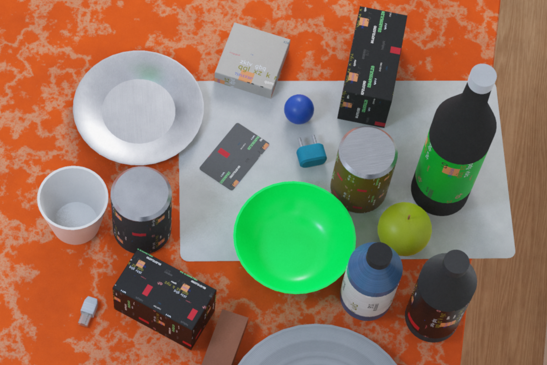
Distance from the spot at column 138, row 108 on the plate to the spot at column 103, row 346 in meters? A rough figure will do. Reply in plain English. Straight-line distance, the spot at column 138, row 108 on the plate to the spot at column 103, row 346: 0.3 m.
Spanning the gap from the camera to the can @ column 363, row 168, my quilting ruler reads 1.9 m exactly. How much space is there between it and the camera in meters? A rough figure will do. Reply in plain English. Along the camera's viewing axis, the can @ column 363, row 168 is 1.9 m out.
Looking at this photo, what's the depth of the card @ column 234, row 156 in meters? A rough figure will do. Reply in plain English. Seen from the camera, the card @ column 234, row 156 lies at a depth of 2 m.
